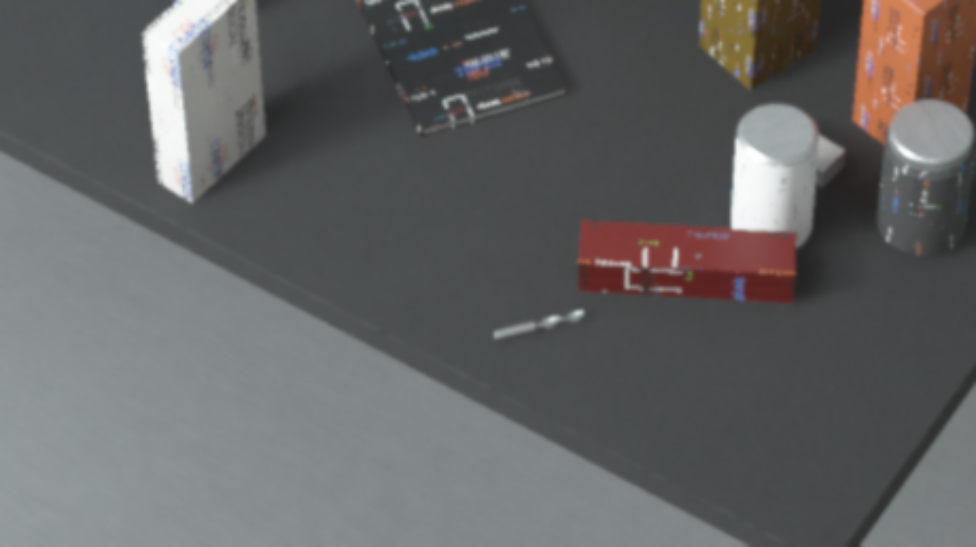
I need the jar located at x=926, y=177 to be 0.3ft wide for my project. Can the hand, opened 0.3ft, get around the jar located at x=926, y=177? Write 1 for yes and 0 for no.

1

